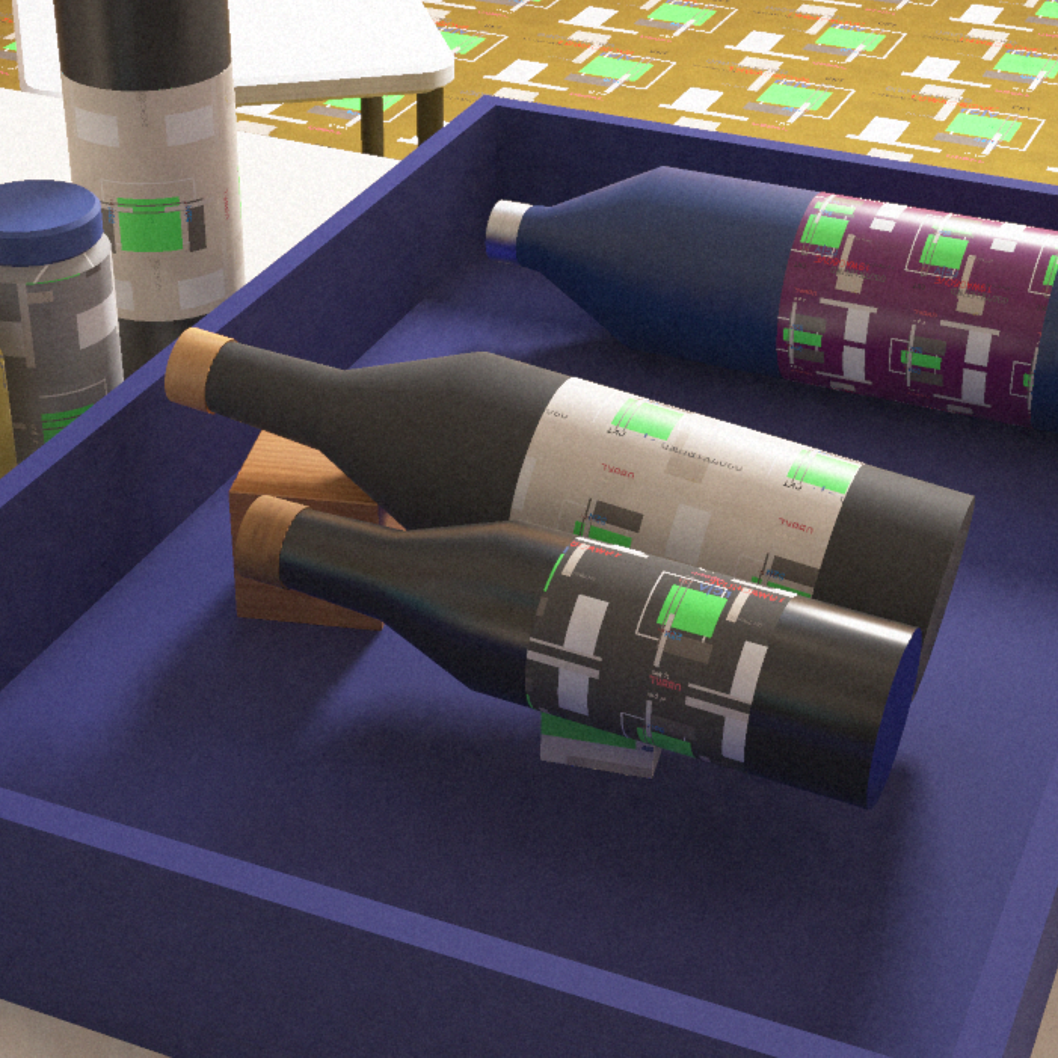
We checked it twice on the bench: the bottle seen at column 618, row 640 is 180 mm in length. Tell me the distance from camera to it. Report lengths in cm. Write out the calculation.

Real size ≈ 18.0 cm (your figure)
Edge pixels: (238, 531), (904, 721)
Size in pixels = √((904 − 238)² + (721 − 531)²) = 693 px
Focal length ≈ 2170 px
Distance = focal length × real size ÷ size in pixels = 2170 × 18.0 ÷ 693 = 56.4 cm
